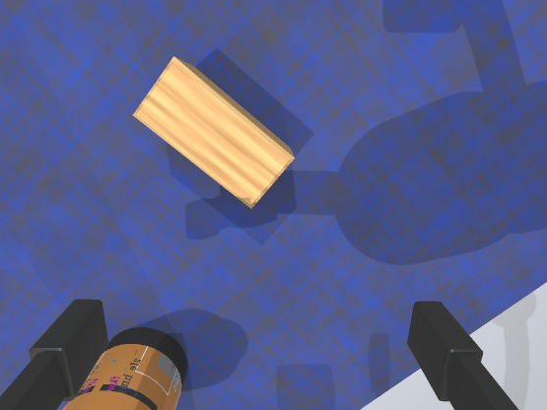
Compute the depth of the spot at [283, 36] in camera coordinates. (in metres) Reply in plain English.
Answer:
Along the camera's viewing axis, the spot at [283, 36] is 0.161 m out.
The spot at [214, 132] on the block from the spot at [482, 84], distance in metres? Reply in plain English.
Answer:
In the real scene, the spot at [214, 132] on the block and the spot at [482, 84] are separated by 0.132 m, point to point.
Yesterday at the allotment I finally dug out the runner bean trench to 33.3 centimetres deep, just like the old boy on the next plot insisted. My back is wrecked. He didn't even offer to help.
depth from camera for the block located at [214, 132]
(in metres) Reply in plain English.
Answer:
Relative to the camera, the block located at [214, 132] sits at a depth of 0.136 m.
